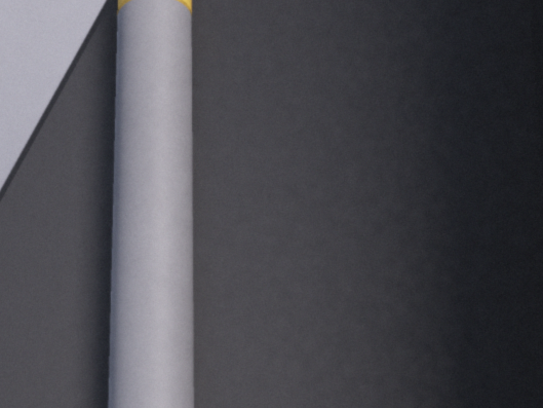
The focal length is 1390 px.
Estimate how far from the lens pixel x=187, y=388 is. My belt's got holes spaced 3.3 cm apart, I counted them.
24.3 cm.
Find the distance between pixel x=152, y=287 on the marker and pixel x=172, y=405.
2.2 cm.
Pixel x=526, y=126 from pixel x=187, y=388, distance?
9.2 cm.
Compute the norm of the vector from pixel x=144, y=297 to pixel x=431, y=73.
8.3 cm.
